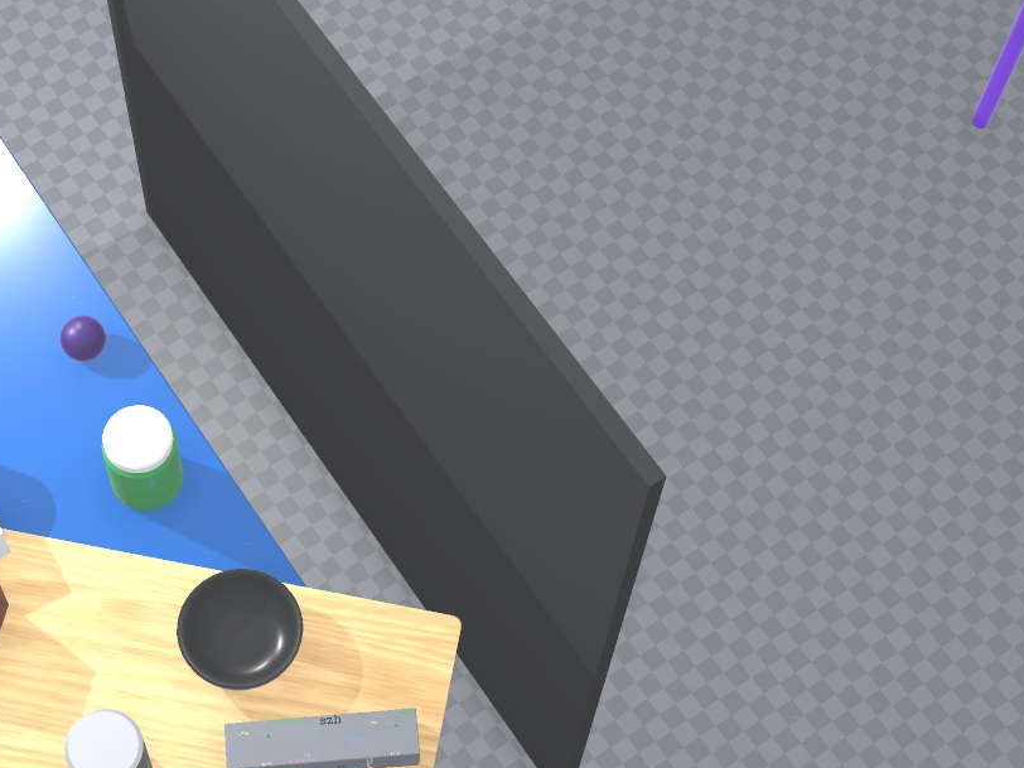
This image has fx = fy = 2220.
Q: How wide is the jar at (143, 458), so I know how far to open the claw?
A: 0.07 m
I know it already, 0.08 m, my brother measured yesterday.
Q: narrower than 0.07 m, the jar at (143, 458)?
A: No
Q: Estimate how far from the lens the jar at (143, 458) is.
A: 2.42 m
